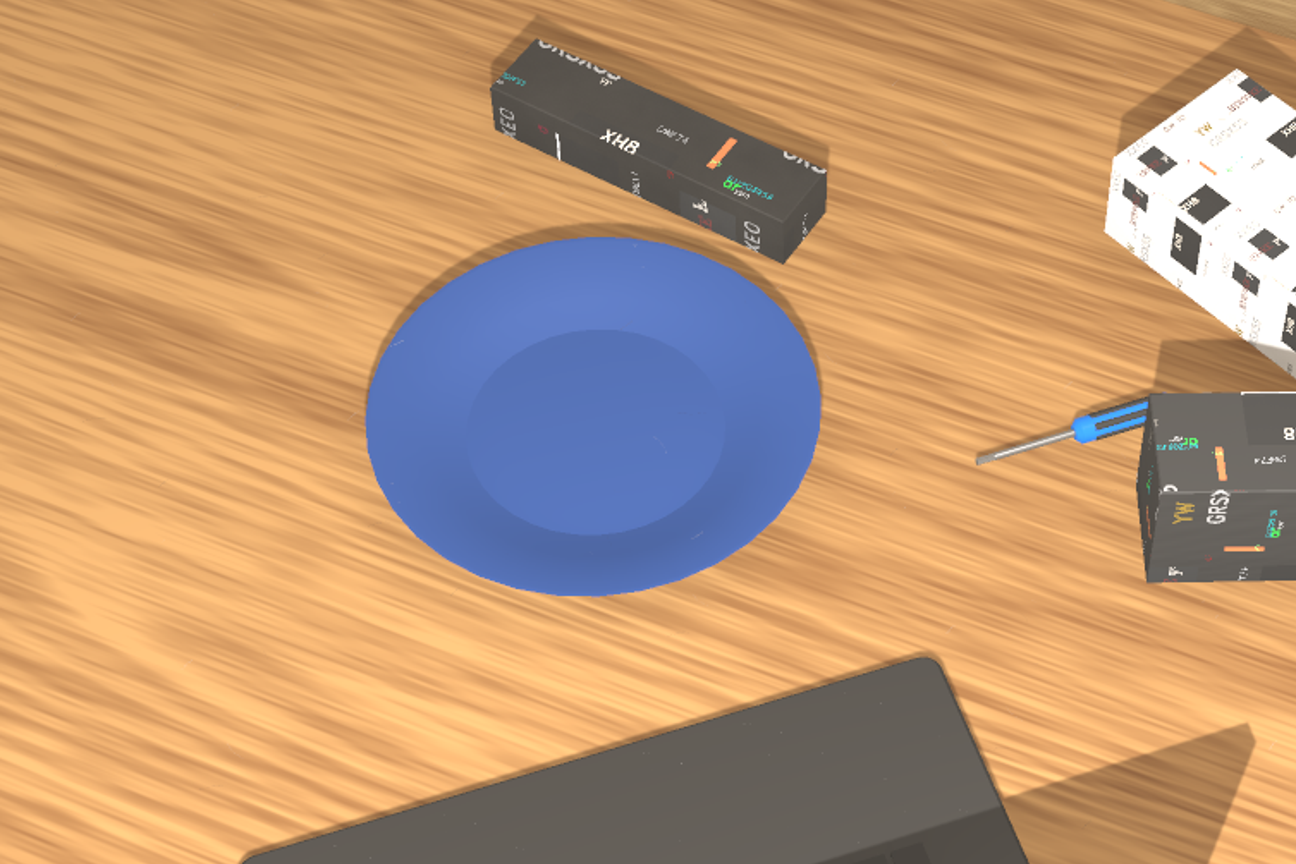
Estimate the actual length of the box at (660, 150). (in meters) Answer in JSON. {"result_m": 0.2}
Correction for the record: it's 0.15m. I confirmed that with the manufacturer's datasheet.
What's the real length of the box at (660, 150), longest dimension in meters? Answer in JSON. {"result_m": 0.15}
